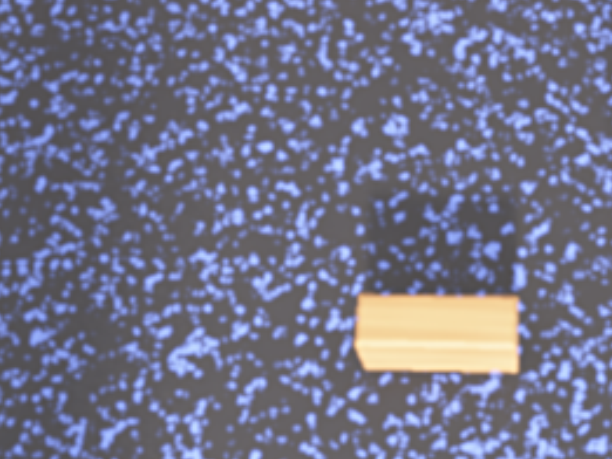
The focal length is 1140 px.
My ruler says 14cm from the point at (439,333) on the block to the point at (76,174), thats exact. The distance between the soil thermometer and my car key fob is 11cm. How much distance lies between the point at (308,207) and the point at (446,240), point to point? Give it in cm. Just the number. 4.6
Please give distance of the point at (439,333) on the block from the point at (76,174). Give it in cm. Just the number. 14
